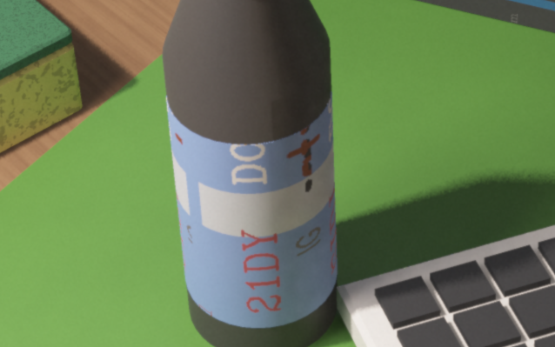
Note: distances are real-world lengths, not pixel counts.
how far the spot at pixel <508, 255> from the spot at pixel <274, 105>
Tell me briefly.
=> Somewhere around 11.8 centimeters.
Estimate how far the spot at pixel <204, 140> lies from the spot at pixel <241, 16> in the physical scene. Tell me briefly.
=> The distance is about 4.3 centimeters.
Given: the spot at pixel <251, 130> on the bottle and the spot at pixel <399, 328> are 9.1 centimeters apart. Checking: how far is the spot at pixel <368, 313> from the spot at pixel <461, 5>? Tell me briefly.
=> Straight line: 16.6 centimeters.
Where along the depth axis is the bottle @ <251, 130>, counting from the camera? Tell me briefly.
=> That's 52.9 centimeters.
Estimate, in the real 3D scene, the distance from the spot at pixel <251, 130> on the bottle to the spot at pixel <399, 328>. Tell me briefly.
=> I get 9.1 centimeters.
